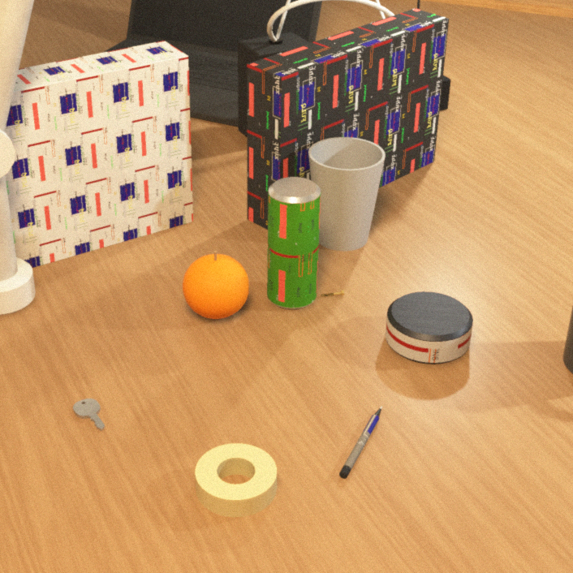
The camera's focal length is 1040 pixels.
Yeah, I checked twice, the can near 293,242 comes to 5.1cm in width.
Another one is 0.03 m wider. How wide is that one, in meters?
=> Going by the figure you gave, it's 0.081 m.
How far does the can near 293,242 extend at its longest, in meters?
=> 0.139 m.
